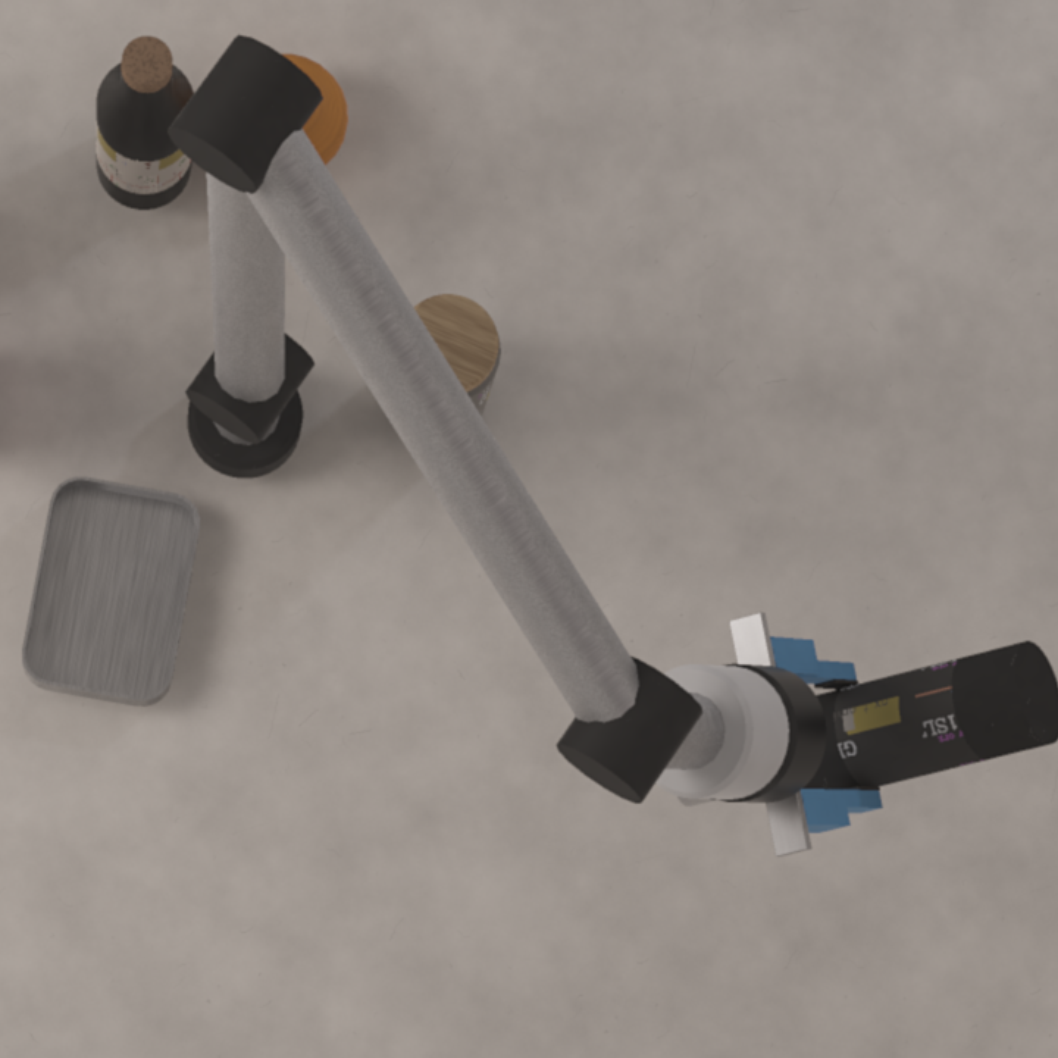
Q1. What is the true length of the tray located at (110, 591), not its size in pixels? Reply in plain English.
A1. It's 0.13 m long.

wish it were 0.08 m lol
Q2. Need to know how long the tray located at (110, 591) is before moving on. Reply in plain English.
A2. Around 0.13 m long.

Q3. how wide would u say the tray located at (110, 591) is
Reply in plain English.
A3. Something like 0.09 m.

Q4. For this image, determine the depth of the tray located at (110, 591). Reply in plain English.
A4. It's roughly 3.24 m from the lens.

